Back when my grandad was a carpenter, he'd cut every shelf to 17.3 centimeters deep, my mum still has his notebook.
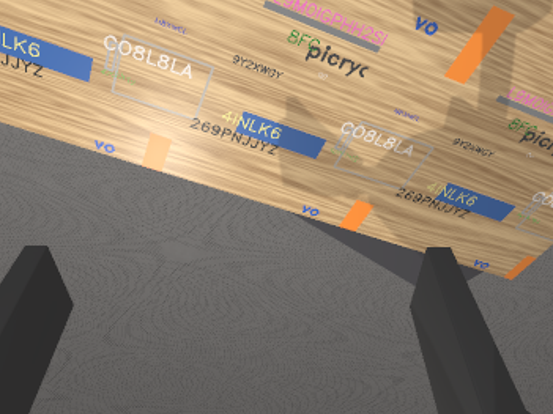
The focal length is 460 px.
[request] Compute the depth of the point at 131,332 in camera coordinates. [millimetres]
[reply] 1798 mm, roughly.
